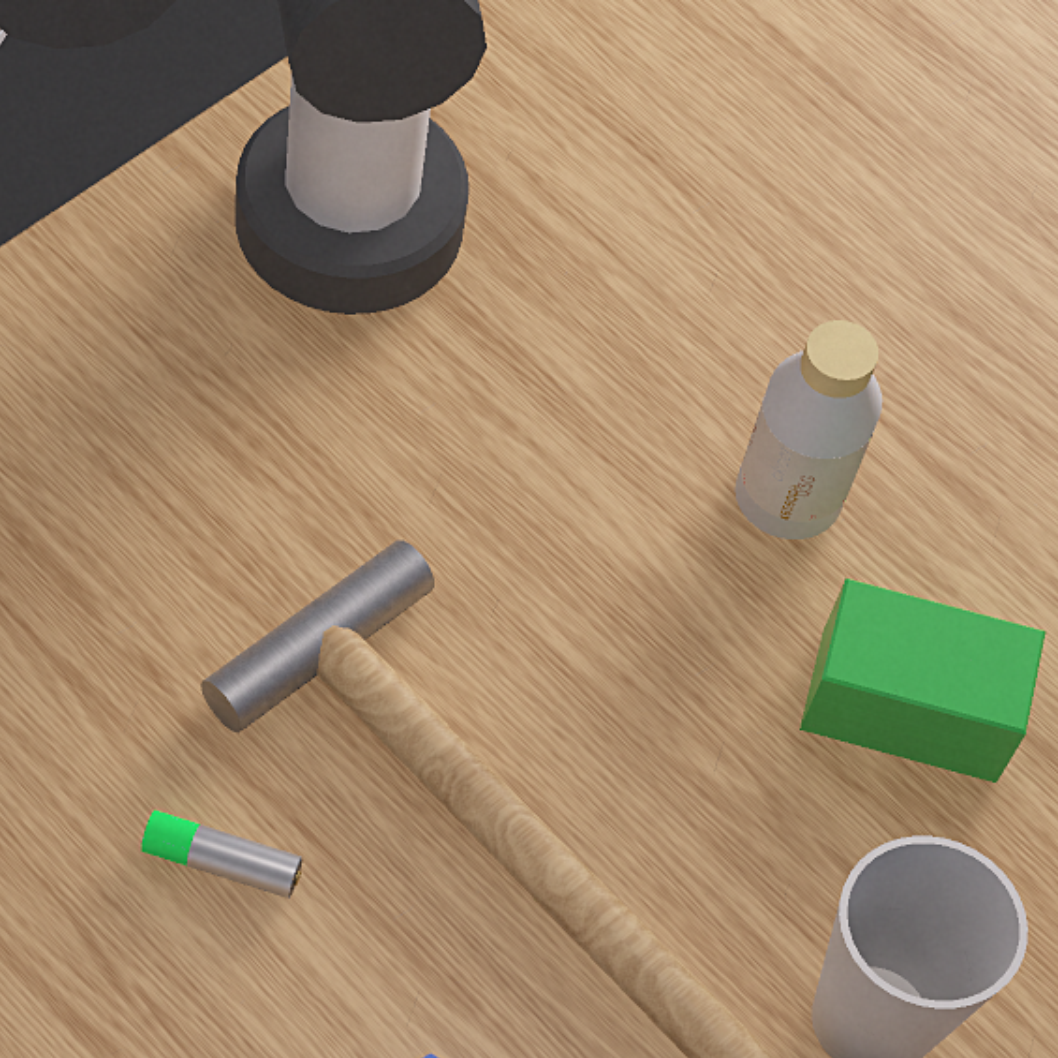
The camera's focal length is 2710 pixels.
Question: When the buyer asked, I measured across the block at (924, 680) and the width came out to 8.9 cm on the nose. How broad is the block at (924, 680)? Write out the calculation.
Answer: True size = 8.9 cm (from the question)
Answer: 8.9 cm
